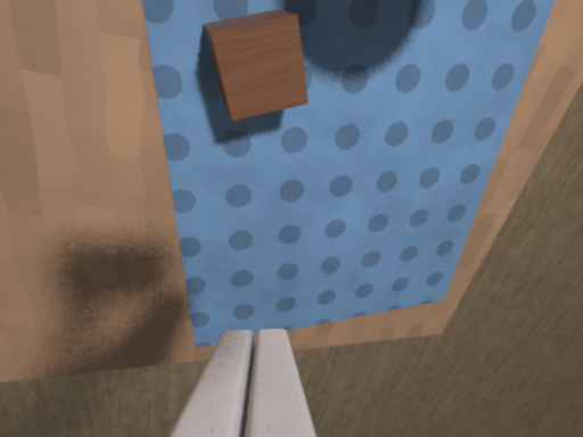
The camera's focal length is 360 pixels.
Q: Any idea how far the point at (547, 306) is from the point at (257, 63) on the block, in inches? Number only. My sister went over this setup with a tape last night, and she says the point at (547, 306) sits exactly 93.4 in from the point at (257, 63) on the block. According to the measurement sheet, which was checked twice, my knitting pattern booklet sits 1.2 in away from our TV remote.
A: 93.4
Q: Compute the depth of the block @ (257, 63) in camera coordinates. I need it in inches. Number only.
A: 6.7
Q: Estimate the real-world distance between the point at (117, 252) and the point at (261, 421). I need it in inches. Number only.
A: 8.7
